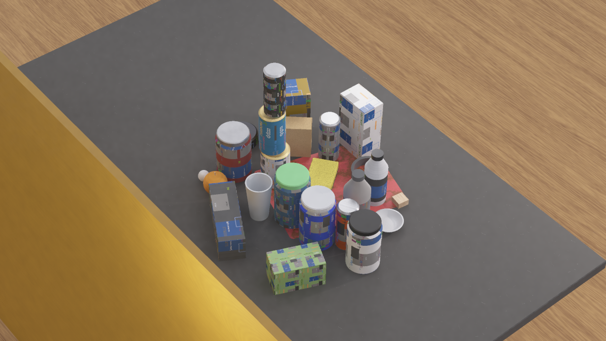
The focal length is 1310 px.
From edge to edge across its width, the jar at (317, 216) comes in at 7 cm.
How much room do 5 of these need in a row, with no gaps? 35 cm
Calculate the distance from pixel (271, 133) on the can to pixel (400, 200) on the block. 30 cm
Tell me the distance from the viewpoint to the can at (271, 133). 262 cm
